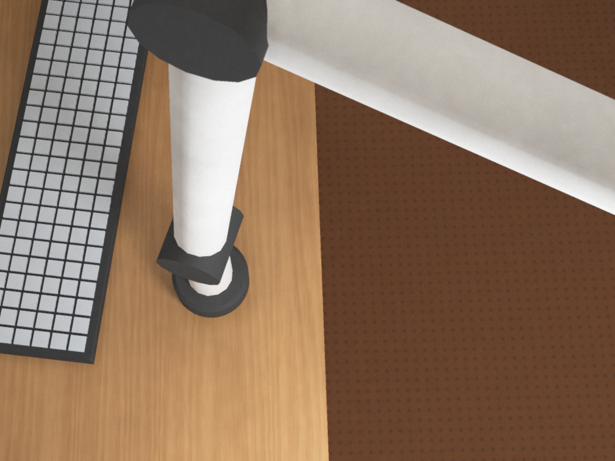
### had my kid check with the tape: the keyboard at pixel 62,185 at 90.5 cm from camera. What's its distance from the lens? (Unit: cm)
90.5

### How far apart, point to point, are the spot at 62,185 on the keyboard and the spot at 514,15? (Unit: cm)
110.7

